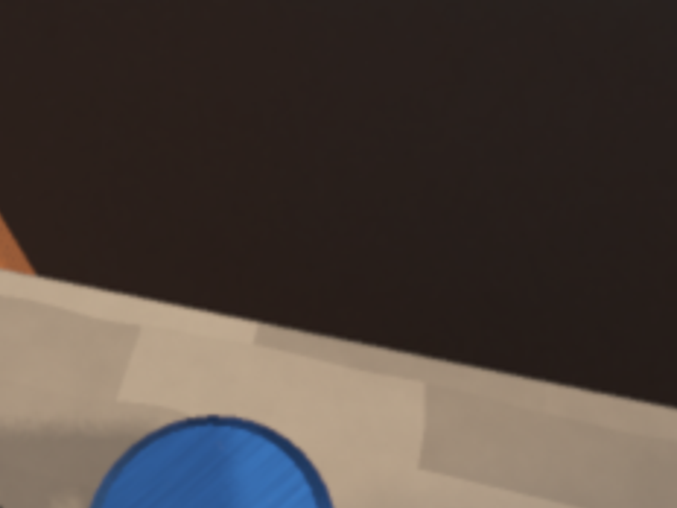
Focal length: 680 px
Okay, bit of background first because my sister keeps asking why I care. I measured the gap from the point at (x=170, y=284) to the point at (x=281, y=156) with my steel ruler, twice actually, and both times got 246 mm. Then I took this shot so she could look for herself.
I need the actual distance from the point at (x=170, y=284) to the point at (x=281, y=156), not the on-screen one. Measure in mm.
246 mm.
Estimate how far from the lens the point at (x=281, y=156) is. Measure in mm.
509 mm.
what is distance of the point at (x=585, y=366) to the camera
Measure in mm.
661 mm.
